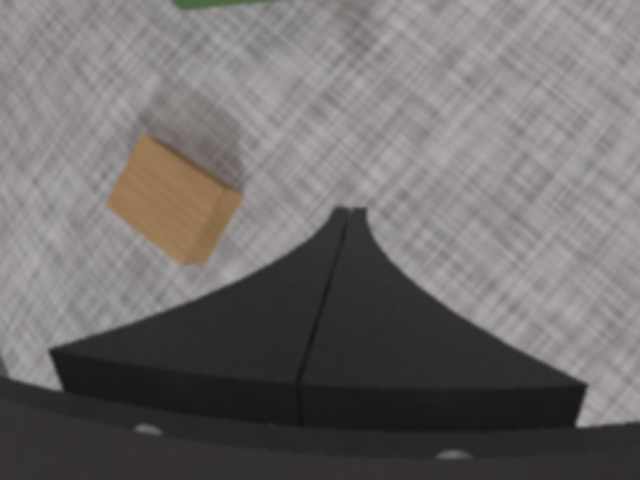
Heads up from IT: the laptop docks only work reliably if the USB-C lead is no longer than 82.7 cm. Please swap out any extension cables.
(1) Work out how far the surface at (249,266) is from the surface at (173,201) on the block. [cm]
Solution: 3.4
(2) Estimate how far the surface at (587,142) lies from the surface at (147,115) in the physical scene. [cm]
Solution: 15.7
